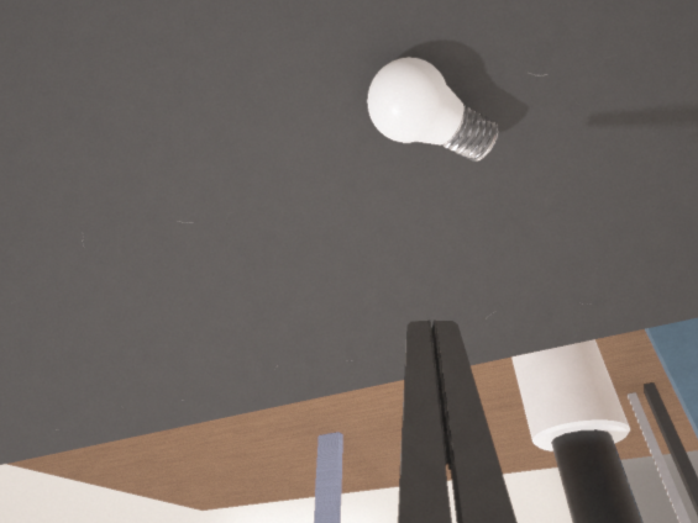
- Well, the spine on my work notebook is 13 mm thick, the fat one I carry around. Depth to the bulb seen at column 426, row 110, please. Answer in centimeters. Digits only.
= 14.1
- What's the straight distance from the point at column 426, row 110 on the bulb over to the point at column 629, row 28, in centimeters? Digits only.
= 7.7
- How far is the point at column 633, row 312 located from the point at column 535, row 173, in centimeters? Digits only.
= 15.6
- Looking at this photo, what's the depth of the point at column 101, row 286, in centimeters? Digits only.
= 26.8
